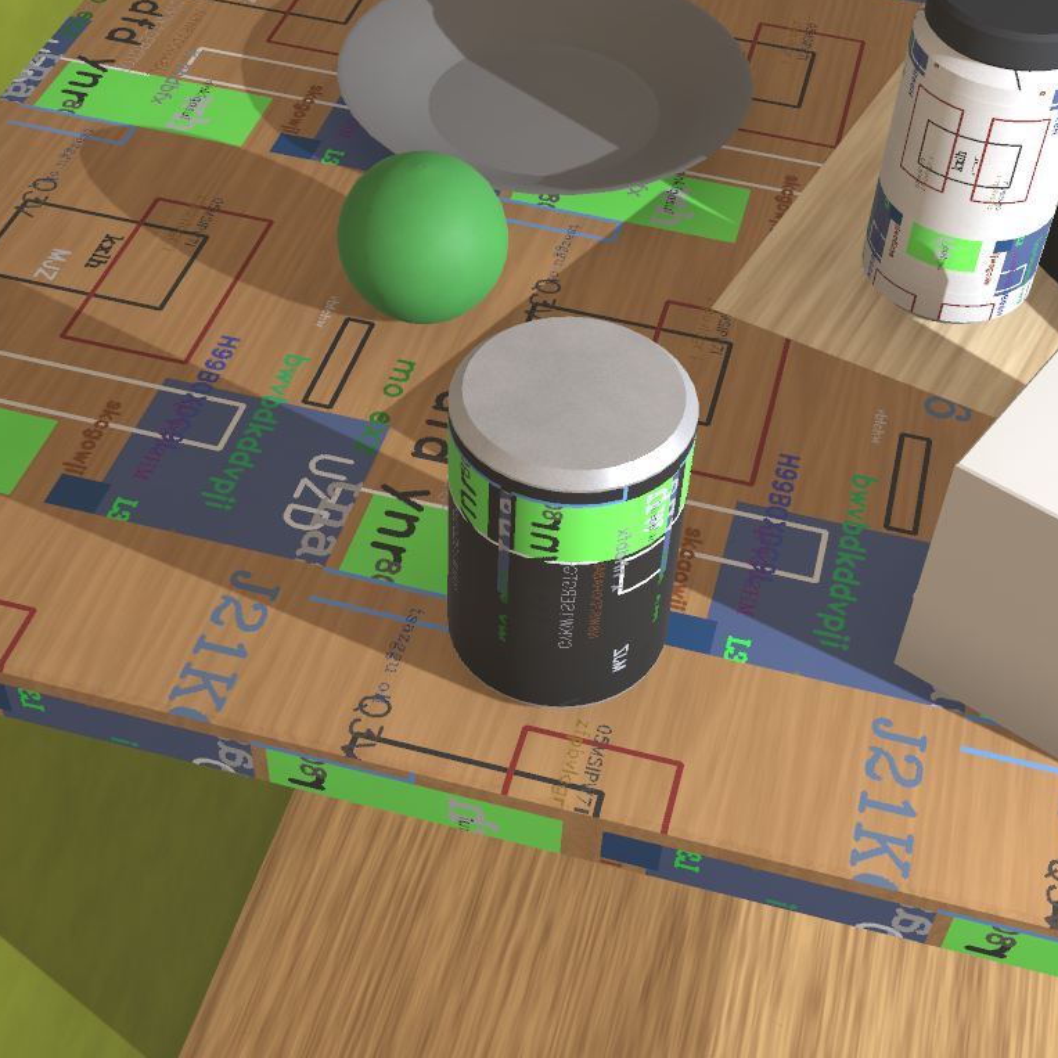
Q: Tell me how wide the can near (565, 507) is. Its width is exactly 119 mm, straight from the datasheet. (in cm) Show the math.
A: Real span: about 11.9 cm (your figure)
Answer: 11.9 cm
